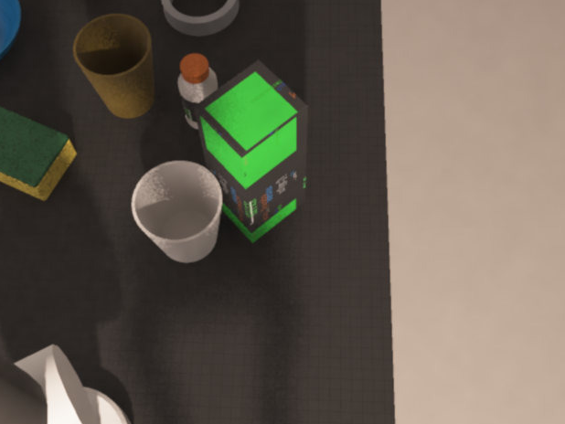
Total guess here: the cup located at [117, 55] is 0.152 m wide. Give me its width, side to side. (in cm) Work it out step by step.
Distance ≈ 81.2 cm
Opposite edges: (92, 84), (151, 43)
Span in the image = √((151 - 92)² + (84 - 43)²) = 72 px
Focal length ≈ 750 px
True span = distance · span in the image / focal length = 81.2 · 72 / 750 = 7.8 cm
